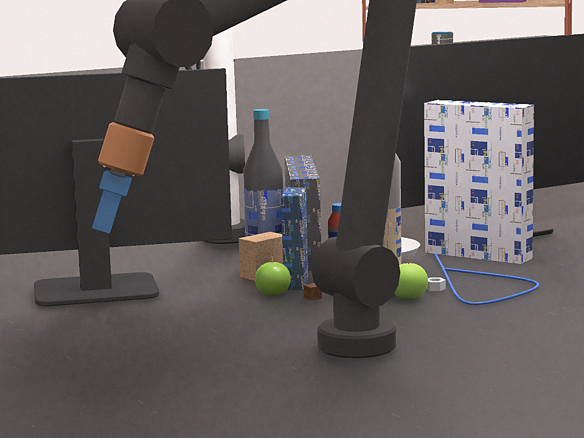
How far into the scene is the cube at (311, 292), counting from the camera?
About 2.38 metres
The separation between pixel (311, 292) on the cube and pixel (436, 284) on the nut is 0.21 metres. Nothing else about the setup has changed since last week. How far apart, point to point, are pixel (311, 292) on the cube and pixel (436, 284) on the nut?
0.21 metres
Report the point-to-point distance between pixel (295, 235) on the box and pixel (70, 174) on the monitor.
About 0.39 metres
